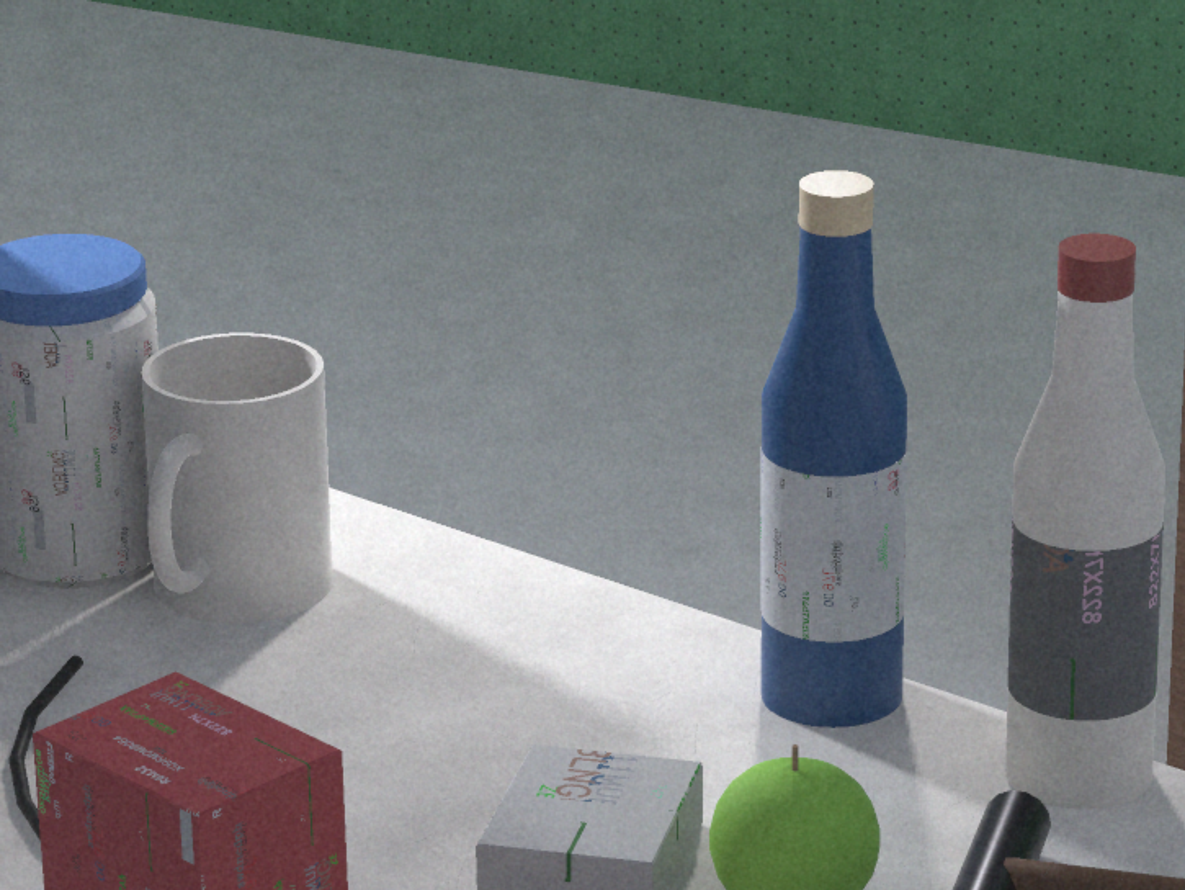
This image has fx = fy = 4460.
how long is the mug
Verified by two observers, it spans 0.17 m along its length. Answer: 0.17 m
